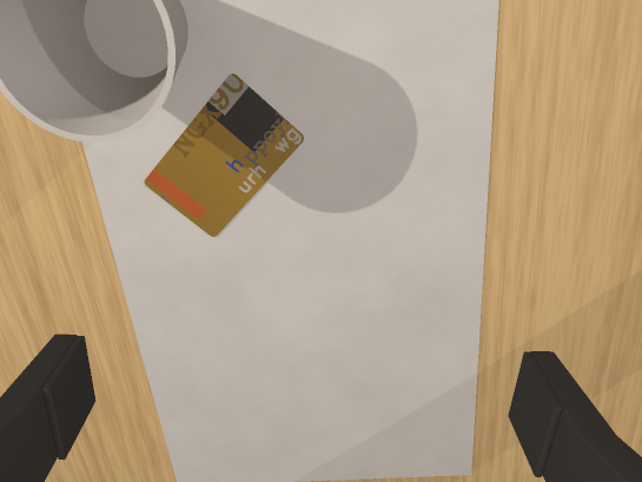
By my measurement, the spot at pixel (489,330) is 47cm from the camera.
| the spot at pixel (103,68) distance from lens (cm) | 37 |
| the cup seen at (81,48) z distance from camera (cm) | 36 |
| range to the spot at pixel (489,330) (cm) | 47 |
